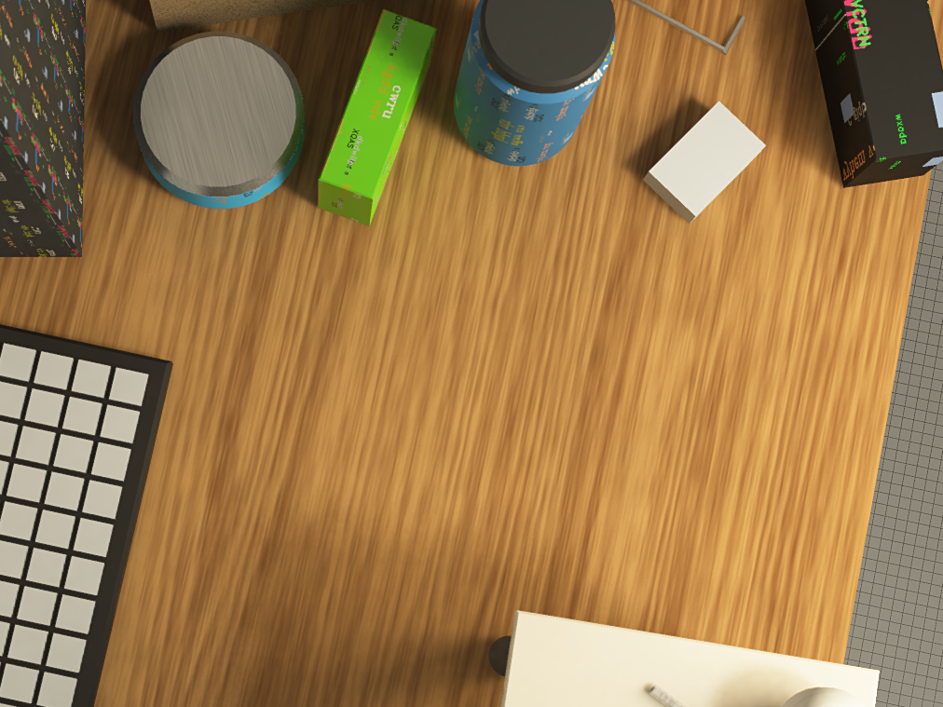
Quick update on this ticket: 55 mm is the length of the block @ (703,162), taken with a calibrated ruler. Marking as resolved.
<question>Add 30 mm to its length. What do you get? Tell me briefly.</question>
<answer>It works out to 85 mm.</answer>
